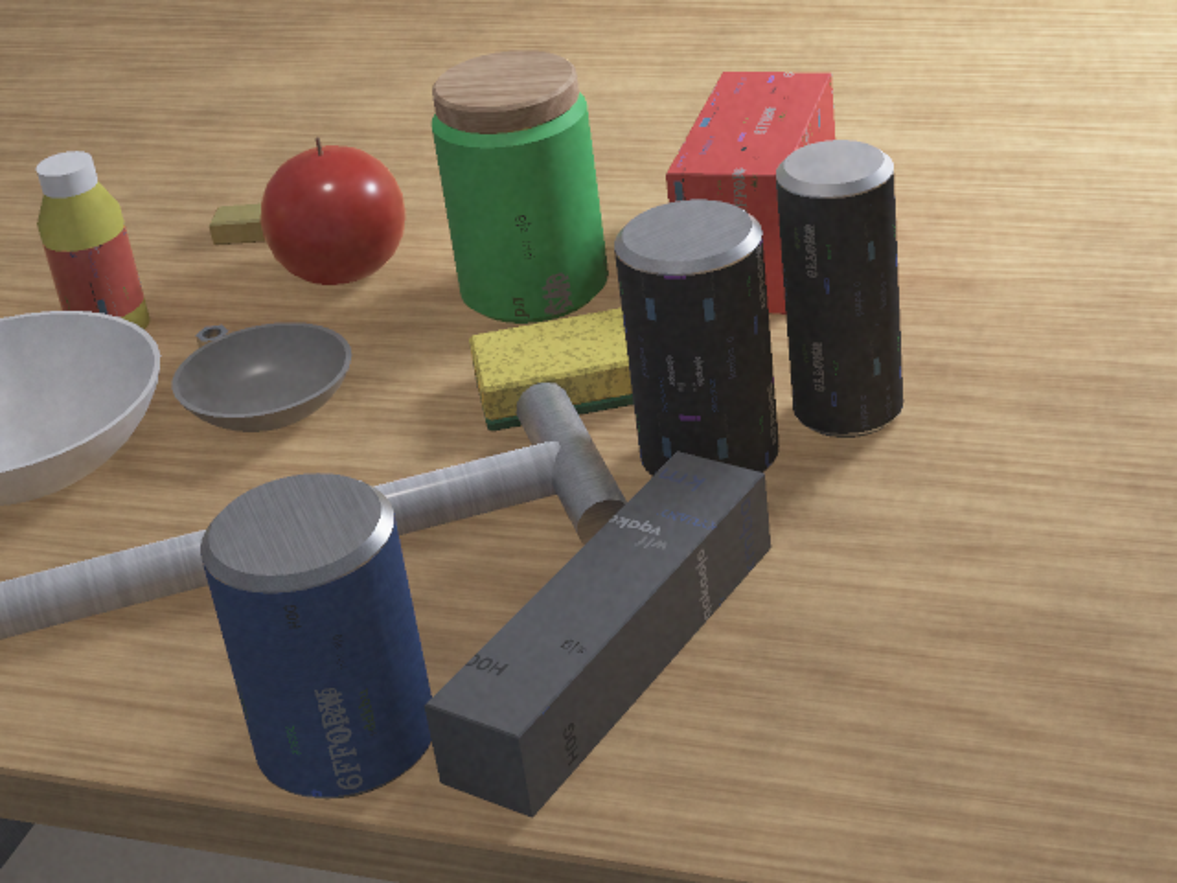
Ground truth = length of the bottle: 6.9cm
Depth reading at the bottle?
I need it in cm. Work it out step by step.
Actual size: about 6.9 cm (as stated)
Endpoints: (60, 153), (106, 314)
Apparent size = sqrt((106 - 60)^2 + (314 - 153)^2) = 167 px
Focal length: about 2060 px
Distance = focal length * actual size / apparent size = 2060 * 6.9 / 167 = 85.1 cm
